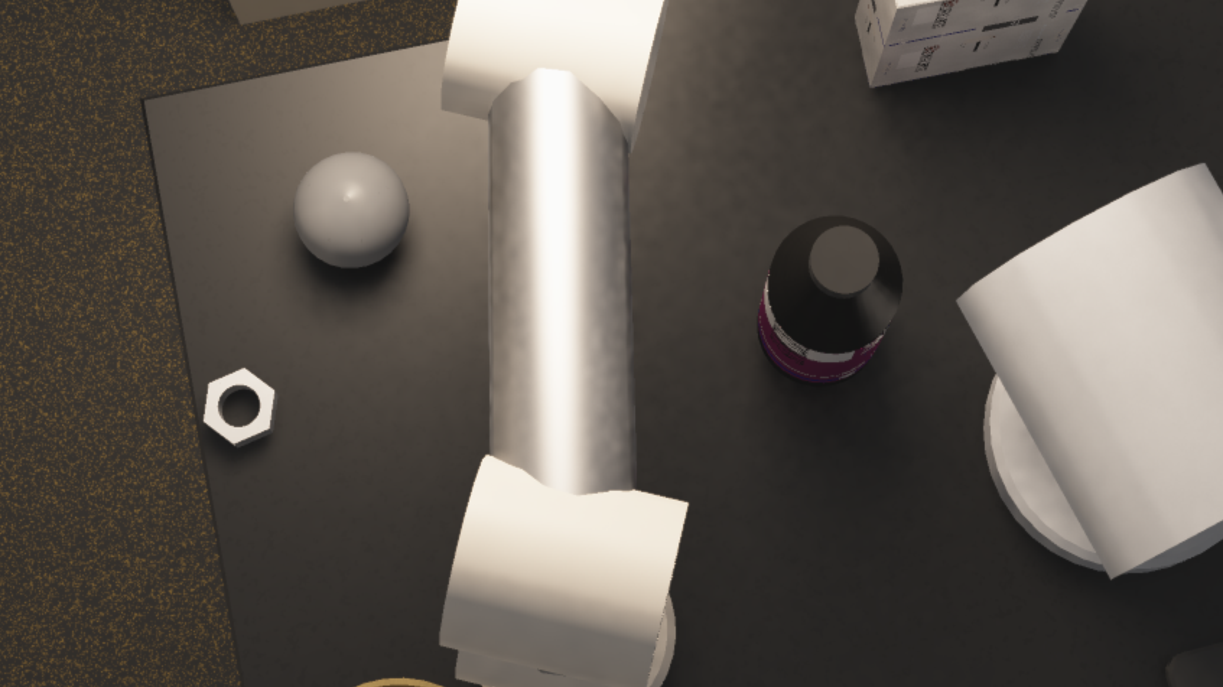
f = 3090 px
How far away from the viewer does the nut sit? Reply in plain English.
150 centimeters from the camera.
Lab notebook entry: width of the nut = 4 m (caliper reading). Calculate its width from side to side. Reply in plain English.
4 m can't be right. It looks like about 4 centimeters.
